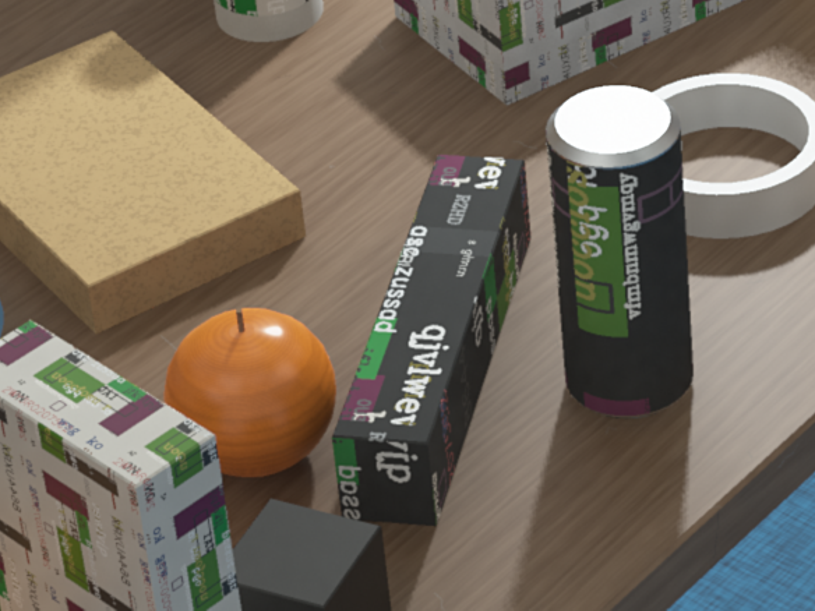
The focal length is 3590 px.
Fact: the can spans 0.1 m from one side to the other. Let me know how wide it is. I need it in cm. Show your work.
Actual span ~ 10.0 cm (your figure)
No estimate is needed, so the answer is 10.0 cm.
